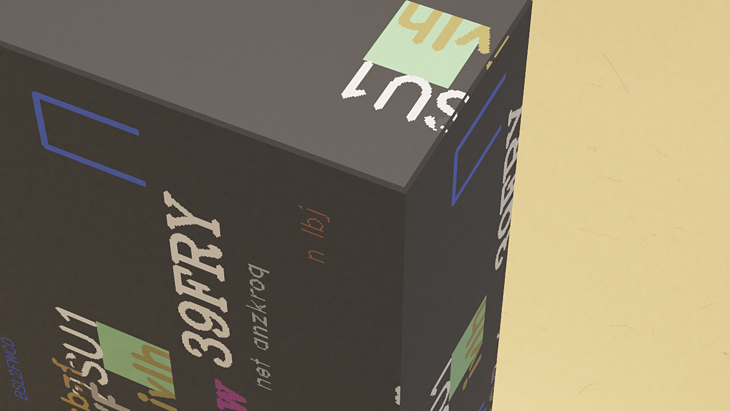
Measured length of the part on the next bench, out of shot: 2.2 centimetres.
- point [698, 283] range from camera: 58.6 centimetres
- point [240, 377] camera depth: 39.6 centimetres
